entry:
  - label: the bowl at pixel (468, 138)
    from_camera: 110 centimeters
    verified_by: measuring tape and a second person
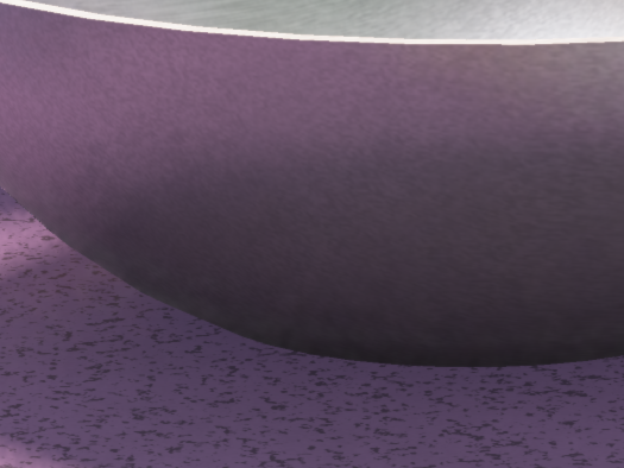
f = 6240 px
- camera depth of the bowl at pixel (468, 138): 110 centimeters
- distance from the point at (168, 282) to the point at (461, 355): 6 centimeters
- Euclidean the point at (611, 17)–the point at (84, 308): 15 centimeters
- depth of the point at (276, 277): 114 centimeters
